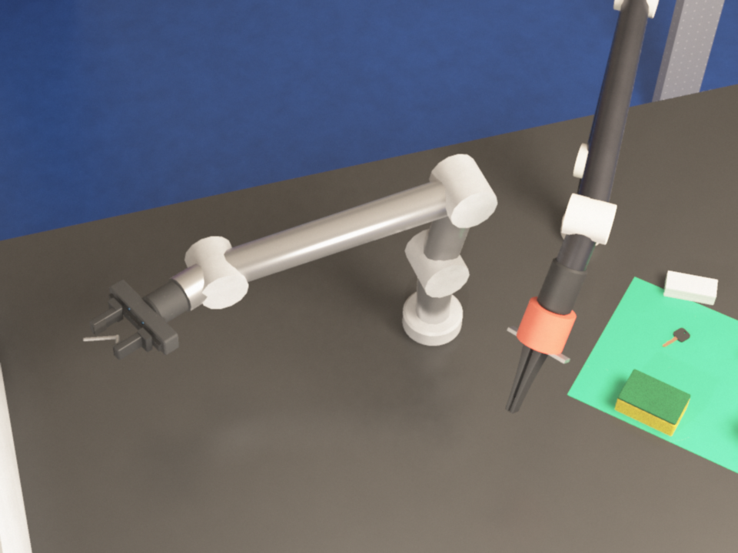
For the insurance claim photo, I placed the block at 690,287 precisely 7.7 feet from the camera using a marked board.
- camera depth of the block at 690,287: 7.7 feet
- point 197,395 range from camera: 7.3 feet
